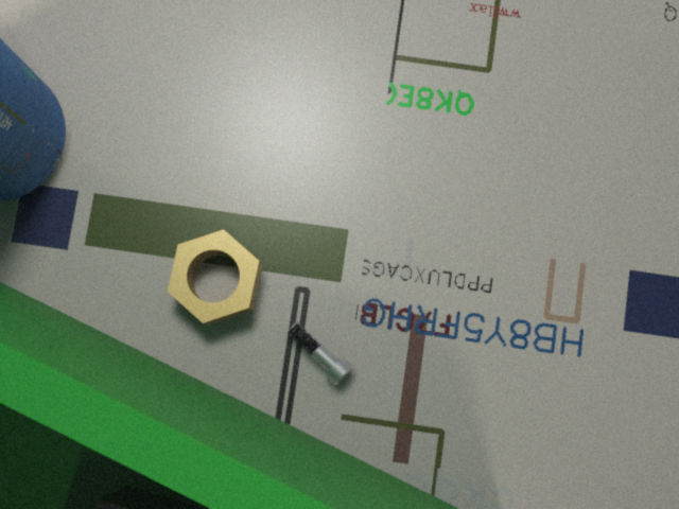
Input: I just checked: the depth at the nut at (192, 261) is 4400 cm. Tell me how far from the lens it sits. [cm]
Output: Roughly 44.1 cm. The 4400 cm figure must have the wrong number or unit.
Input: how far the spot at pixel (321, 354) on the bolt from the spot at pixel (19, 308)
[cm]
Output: Approximately 14.2 cm.
